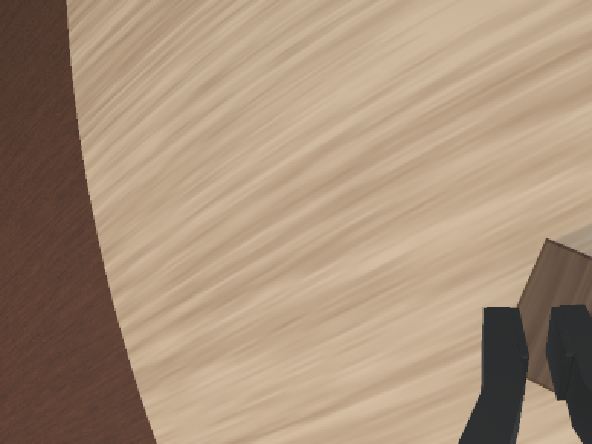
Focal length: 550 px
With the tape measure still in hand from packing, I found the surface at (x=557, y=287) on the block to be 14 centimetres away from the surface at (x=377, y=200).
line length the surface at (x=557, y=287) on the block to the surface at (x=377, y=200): 14 centimetres
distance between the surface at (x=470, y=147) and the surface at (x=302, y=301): 16 centimetres
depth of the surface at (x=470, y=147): 34 centimetres
